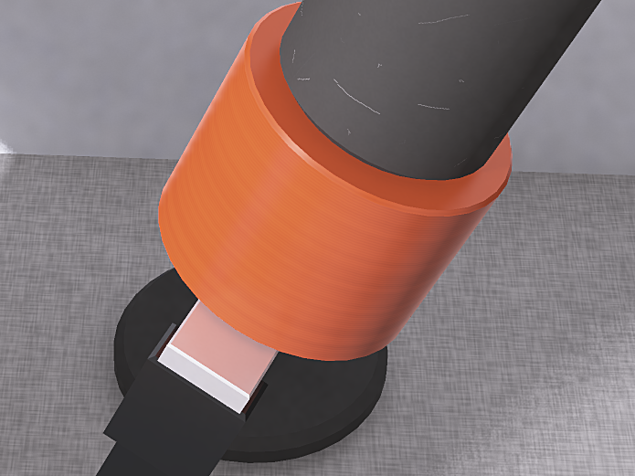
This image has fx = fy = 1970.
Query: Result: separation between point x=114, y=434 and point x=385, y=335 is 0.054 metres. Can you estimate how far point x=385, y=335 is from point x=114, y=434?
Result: 0.054 metres
